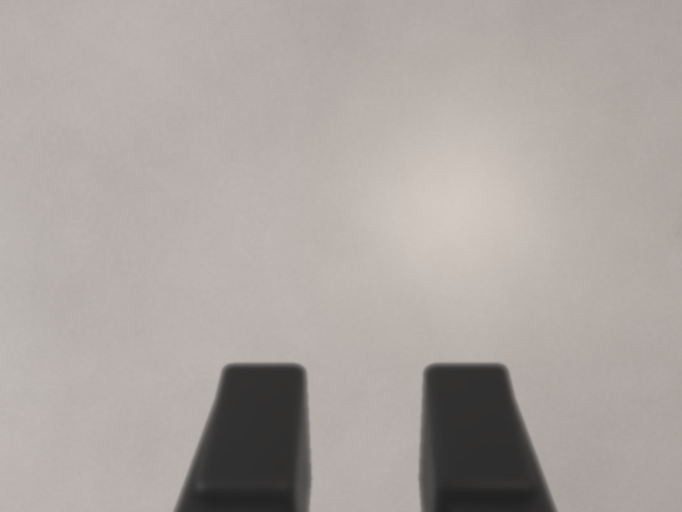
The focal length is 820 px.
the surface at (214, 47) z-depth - 7 inches
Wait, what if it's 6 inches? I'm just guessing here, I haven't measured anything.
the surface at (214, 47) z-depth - 7 inches
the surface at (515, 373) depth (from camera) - 8 inches
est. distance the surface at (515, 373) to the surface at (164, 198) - 4 inches
